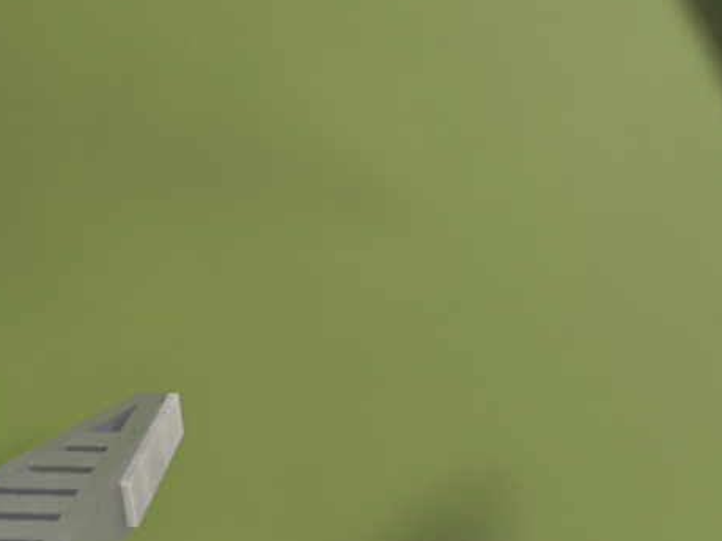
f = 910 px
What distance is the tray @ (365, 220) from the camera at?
6 inches.

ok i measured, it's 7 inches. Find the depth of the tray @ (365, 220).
7 inches.

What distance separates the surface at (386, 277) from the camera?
7 inches.

